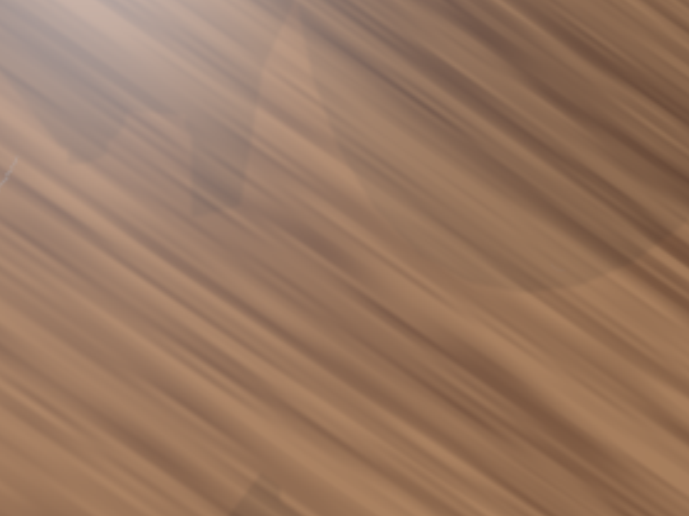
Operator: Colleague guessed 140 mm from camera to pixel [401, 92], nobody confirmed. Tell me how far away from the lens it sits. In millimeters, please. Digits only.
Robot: 184
